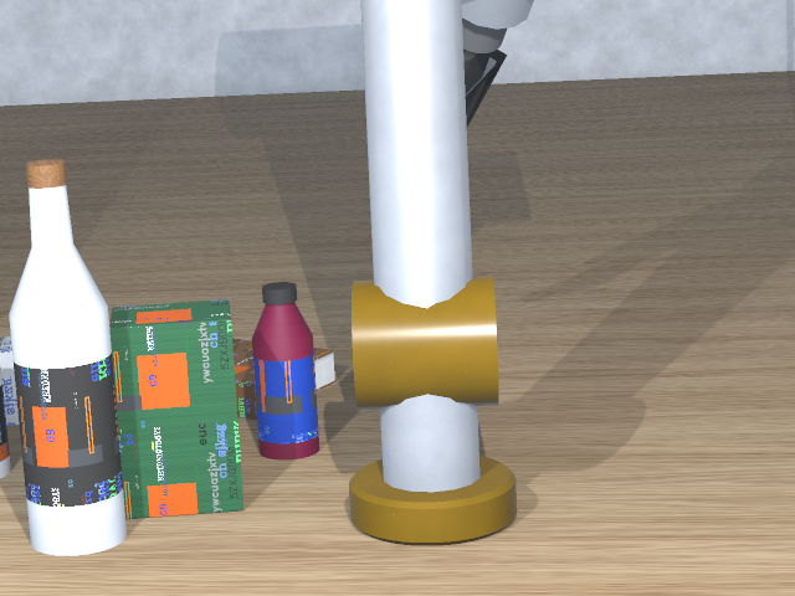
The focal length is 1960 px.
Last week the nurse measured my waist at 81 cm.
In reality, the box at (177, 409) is 10 cm wide.
